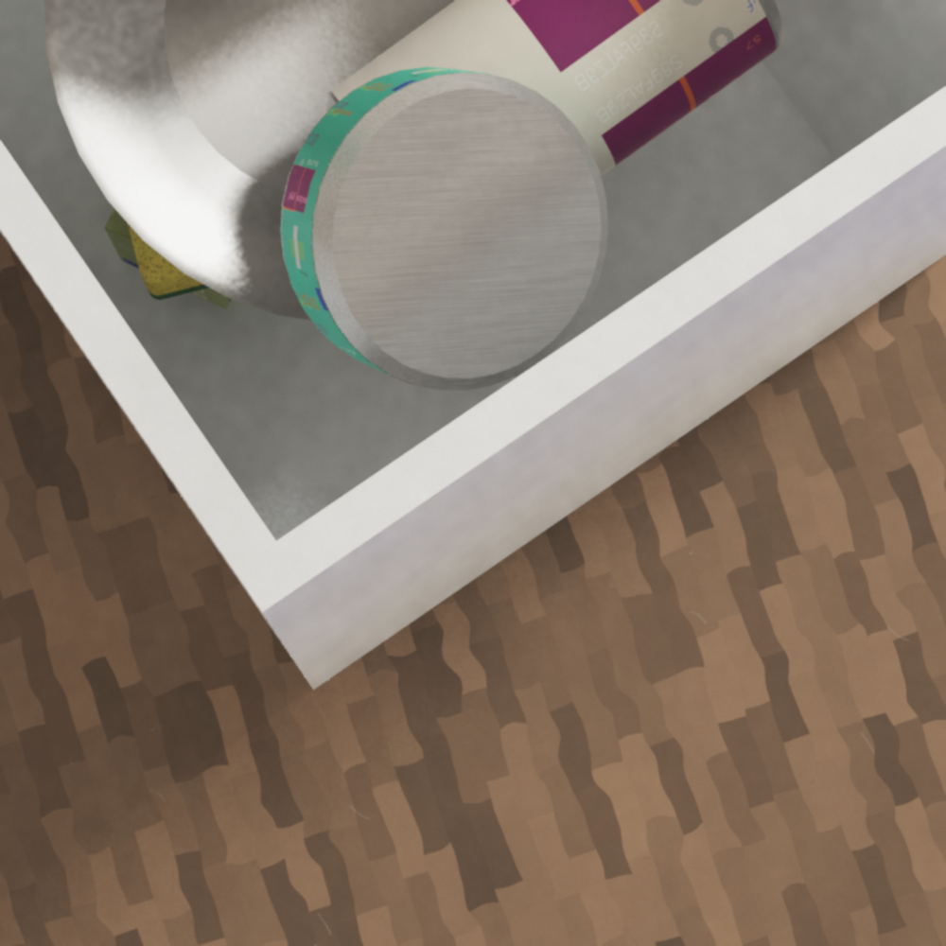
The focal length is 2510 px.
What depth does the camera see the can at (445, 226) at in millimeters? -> 661 mm
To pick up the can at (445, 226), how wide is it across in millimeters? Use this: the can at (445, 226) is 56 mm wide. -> 56 mm
